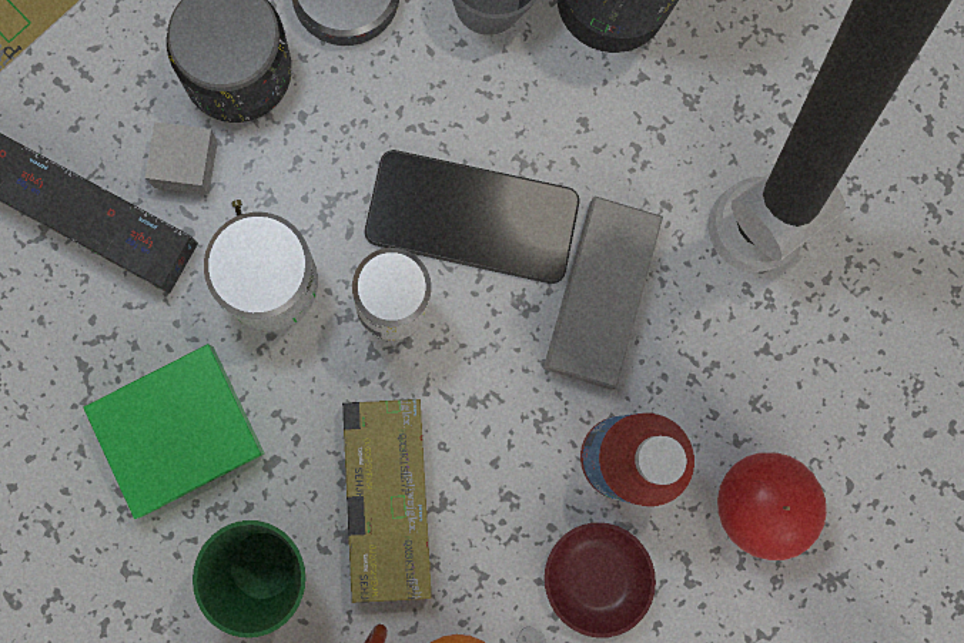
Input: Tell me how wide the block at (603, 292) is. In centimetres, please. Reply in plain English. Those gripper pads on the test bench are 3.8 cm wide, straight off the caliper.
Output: I'd estimate 5.4 cm.
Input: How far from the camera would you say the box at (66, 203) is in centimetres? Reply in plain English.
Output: The depth is 106.7 cm.
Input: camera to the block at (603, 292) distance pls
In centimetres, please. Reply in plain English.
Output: 106.2 cm, roughly.
